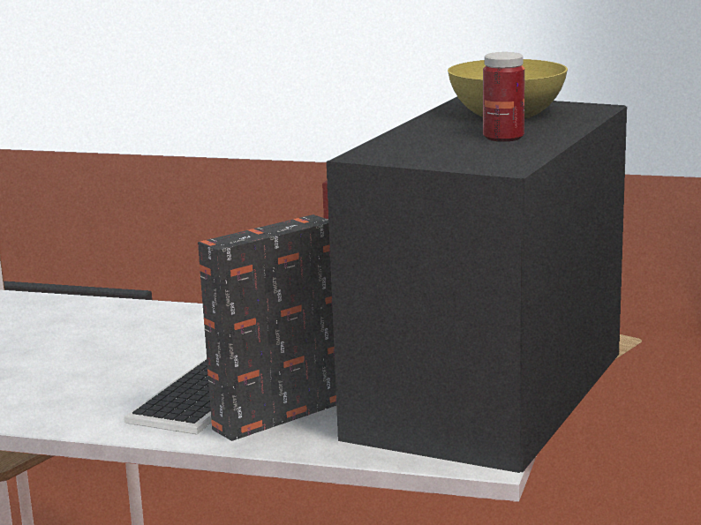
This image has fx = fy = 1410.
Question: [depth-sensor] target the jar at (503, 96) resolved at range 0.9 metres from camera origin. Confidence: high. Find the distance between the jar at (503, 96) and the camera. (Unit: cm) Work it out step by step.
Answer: Depth ≈ 90.0 cm (from the question)
Answer: 90.0 cm
